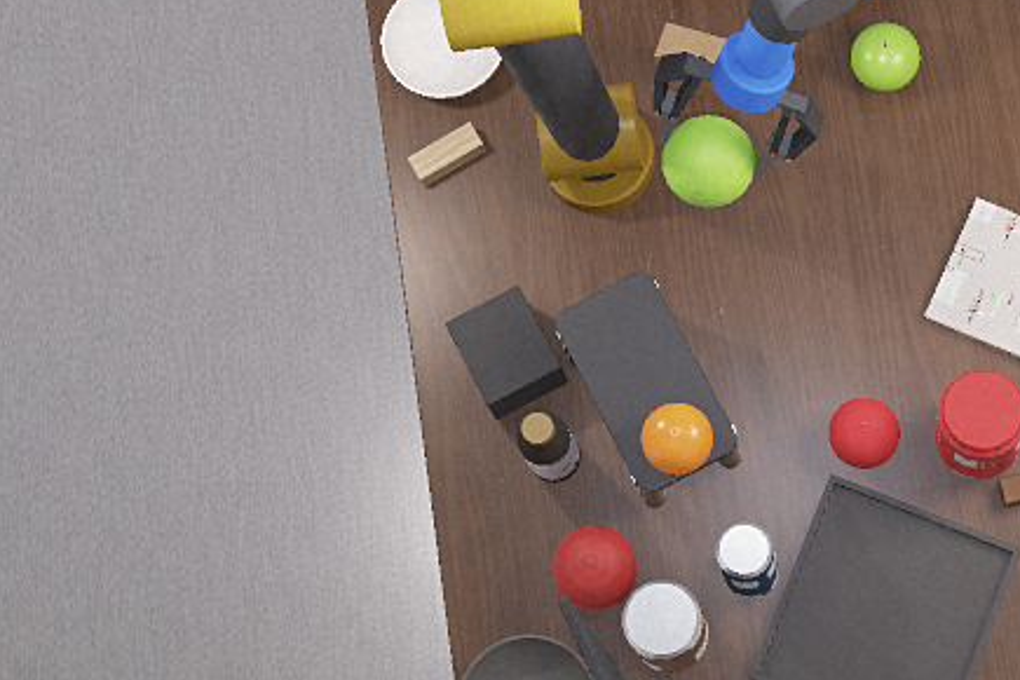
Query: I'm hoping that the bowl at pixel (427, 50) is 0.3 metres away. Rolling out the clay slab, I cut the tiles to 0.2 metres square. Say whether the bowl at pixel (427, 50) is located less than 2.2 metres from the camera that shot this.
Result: no
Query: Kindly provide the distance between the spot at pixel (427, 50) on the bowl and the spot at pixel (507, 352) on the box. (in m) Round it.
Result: approximately 0.4 metres
